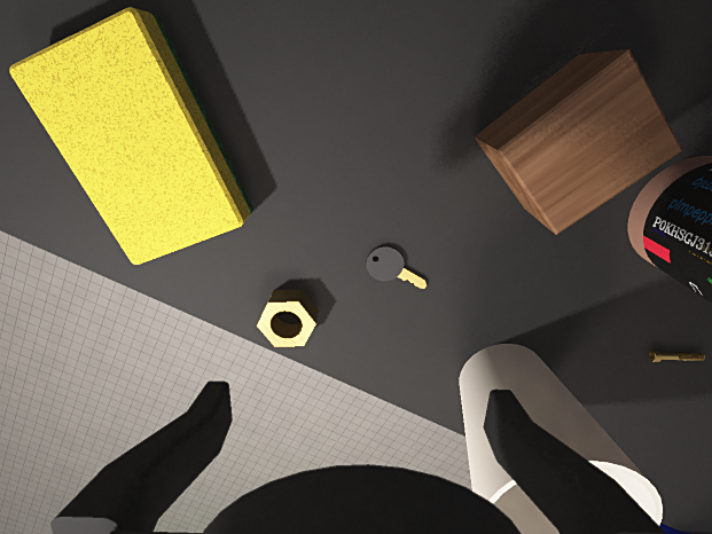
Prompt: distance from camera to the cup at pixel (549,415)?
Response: 8.4 inches

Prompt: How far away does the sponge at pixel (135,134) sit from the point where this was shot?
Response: 8.2 inches

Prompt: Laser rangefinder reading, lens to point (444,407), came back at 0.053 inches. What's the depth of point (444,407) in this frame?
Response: It looks closer to 12.1 inches, so I'd double-check that 0.053 inches.

